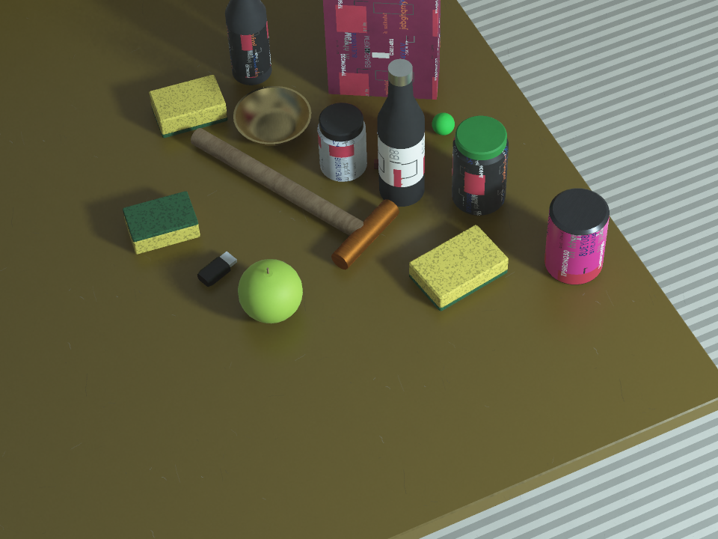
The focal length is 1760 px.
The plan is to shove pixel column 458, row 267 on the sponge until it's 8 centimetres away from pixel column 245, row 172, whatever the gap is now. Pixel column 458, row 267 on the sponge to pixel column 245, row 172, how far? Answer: 33 centimetres.
